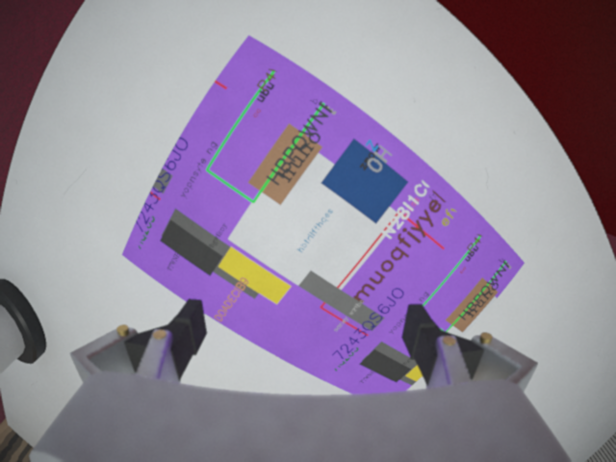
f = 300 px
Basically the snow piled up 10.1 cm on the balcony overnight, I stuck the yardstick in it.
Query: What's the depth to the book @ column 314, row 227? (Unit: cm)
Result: Depth: 14.5 cm.
